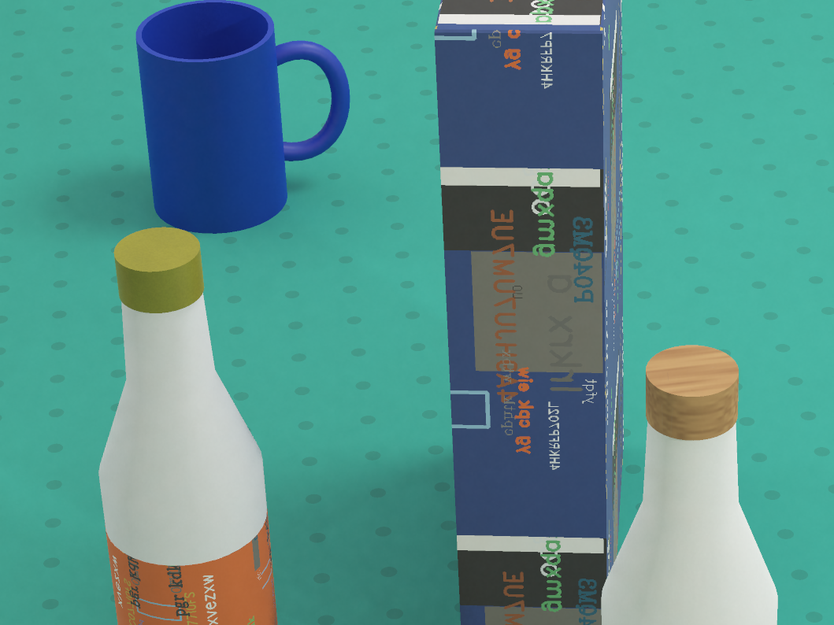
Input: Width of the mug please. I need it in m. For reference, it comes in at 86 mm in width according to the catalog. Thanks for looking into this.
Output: 0.086 m
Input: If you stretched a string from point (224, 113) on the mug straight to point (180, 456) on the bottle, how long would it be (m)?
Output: around 0.348 m
